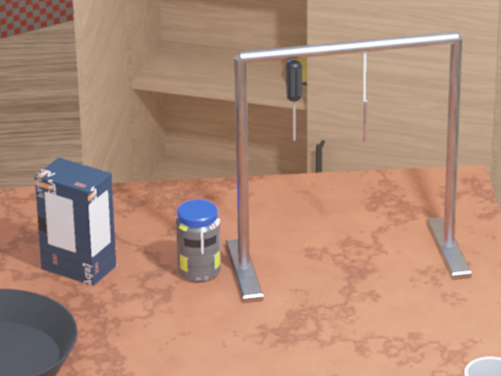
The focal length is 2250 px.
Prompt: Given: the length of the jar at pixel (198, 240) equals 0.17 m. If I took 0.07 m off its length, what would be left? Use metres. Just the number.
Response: 0.1

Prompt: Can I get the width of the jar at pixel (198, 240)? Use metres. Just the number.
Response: 0.09

